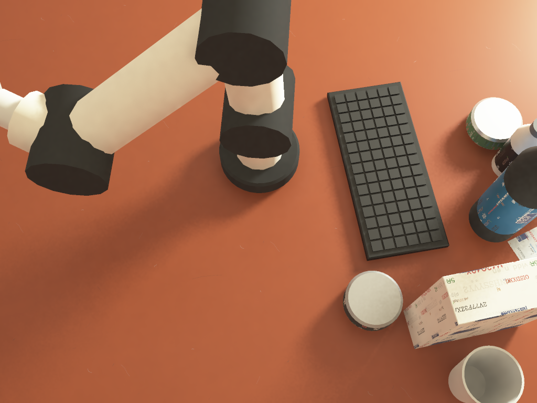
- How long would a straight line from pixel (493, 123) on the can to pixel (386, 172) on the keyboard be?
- 20 centimetres
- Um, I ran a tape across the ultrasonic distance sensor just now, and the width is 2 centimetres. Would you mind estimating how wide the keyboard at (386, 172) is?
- 13 centimetres
